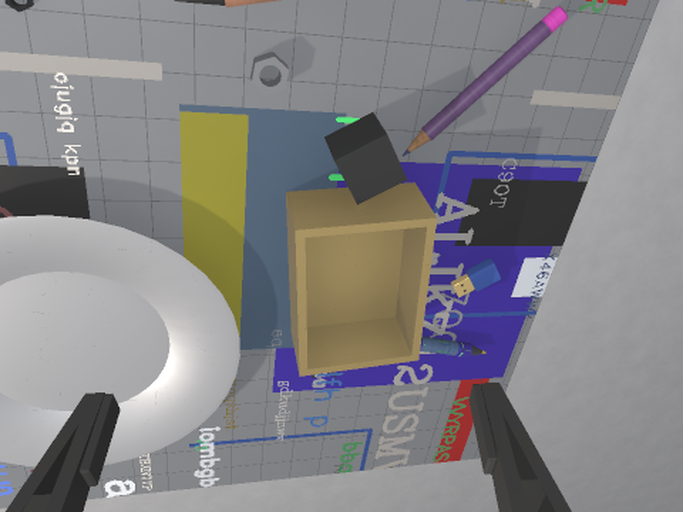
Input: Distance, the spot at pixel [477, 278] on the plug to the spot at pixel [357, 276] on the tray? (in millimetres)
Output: 78
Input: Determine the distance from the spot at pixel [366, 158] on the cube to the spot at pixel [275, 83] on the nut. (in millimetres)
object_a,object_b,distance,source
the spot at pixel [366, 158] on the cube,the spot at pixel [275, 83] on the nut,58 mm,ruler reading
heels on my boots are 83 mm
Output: 58
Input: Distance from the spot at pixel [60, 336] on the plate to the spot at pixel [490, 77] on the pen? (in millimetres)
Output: 286
